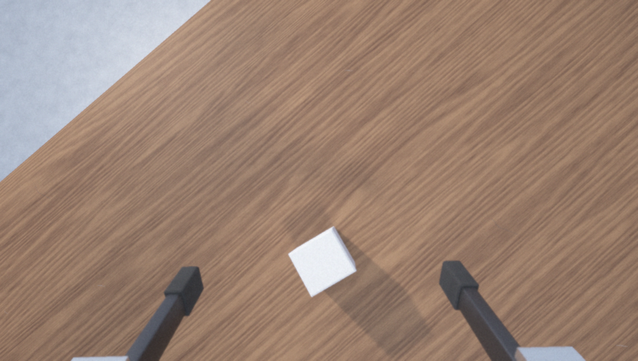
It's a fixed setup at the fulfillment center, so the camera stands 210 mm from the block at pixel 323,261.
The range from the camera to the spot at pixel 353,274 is 245 mm.
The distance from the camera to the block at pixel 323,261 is 210 mm.
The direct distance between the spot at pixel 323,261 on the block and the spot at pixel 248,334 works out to 115 mm.
